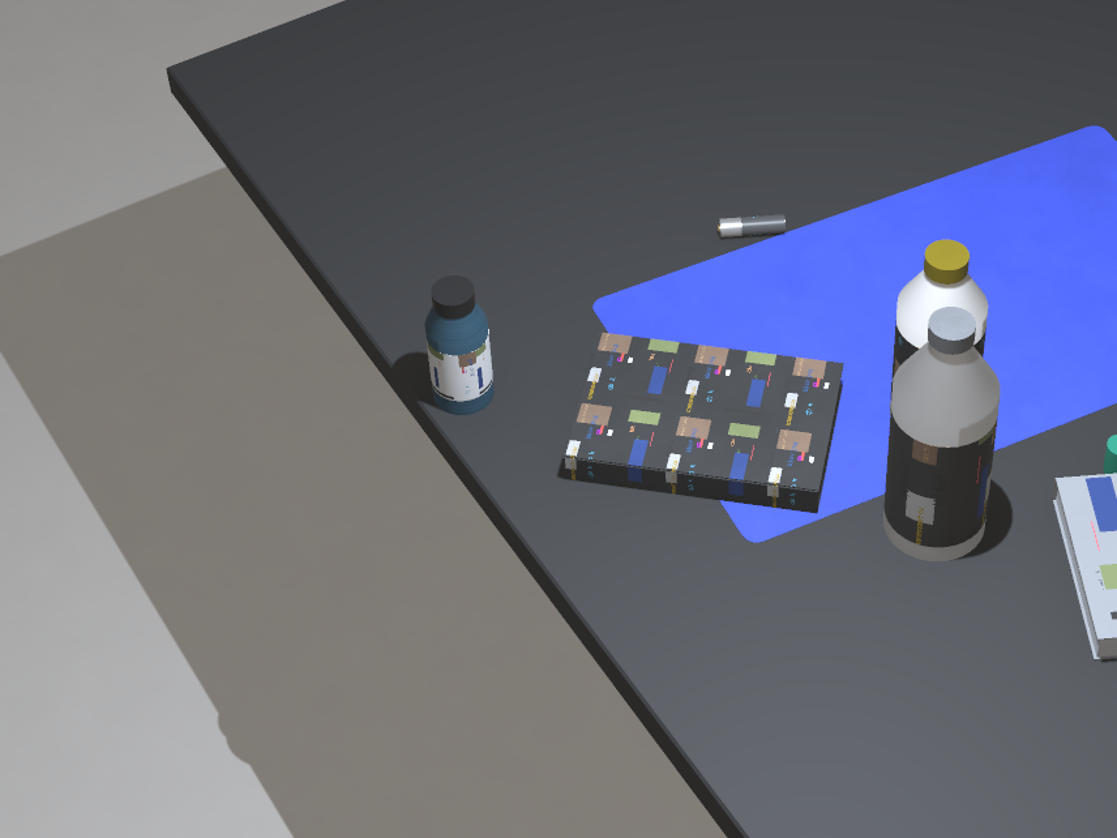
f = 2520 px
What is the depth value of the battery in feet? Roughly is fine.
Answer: 6 ft
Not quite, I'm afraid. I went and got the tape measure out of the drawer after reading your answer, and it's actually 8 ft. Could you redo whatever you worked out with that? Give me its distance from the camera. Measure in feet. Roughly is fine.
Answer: 8 ft
